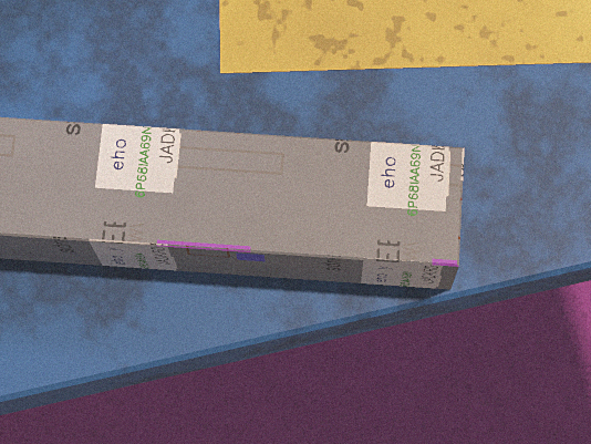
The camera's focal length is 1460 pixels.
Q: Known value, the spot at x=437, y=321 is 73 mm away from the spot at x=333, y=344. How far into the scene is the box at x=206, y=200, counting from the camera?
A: 429 mm.
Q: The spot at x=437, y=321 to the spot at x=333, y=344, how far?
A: It comes to 73 mm.
